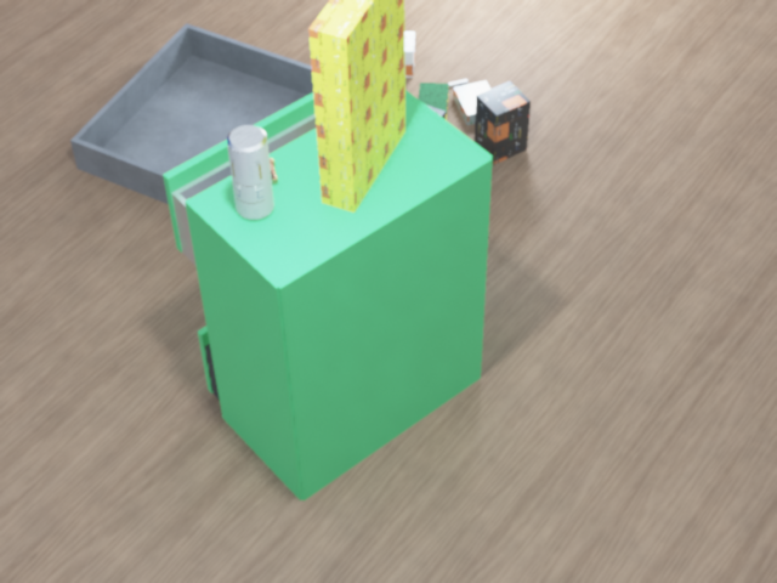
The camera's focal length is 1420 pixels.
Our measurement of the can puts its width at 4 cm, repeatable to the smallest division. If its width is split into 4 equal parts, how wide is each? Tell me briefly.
That comes to 1 cm.
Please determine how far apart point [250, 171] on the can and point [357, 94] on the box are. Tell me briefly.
Straight line: 14 cm.
